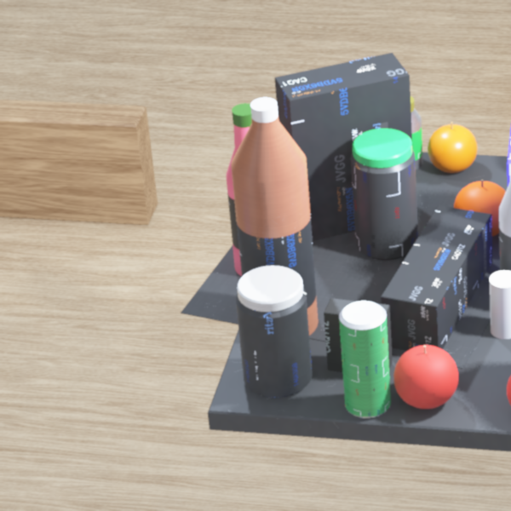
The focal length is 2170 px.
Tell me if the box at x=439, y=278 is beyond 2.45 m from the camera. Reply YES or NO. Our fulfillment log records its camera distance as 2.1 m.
NO
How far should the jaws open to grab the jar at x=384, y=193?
roughly 0.06 m
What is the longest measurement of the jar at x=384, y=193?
roughly 0.14 m
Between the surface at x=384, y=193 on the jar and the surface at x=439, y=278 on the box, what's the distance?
roughly 0.13 m
